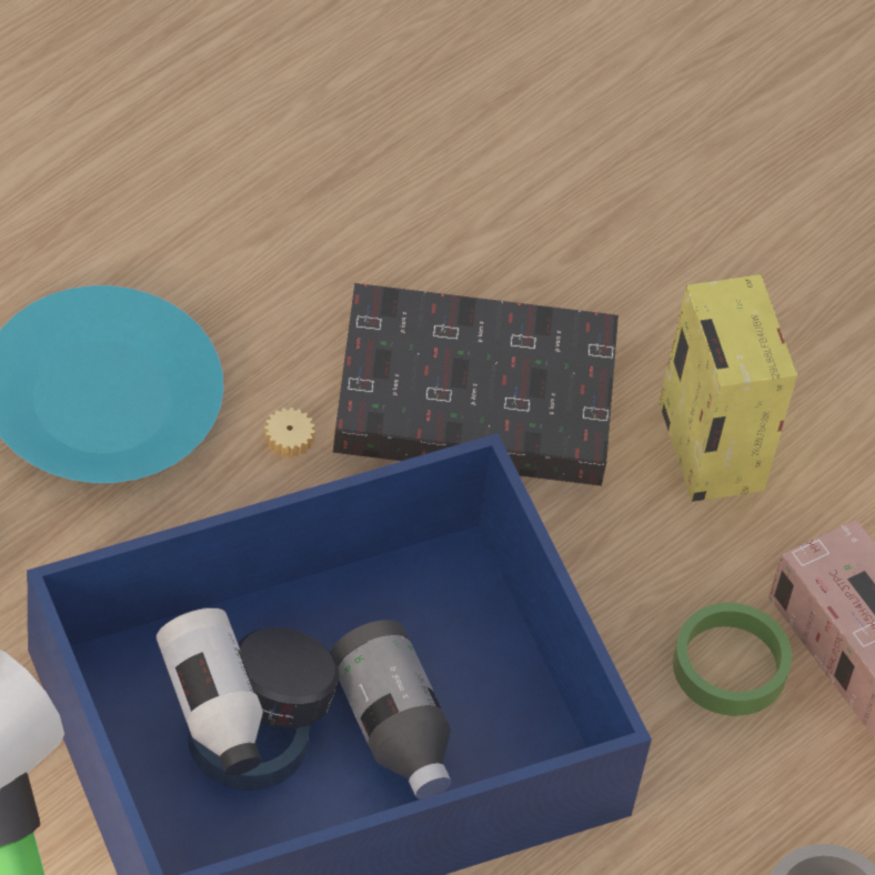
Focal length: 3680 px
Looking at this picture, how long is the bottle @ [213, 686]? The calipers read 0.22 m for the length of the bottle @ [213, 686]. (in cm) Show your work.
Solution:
Actual span ≈ 22.0 cm (from the question)
Answer: 22.0 cm
